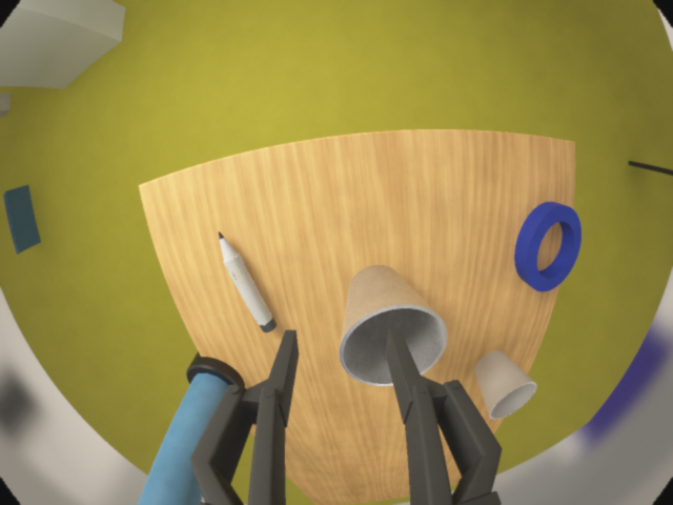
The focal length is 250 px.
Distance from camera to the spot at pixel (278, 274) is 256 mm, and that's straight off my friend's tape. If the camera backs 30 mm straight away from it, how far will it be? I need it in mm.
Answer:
286
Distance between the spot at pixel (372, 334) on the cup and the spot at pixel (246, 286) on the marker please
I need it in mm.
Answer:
135
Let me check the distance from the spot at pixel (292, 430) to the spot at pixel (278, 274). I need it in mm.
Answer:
318
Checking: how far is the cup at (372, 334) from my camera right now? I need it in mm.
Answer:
241
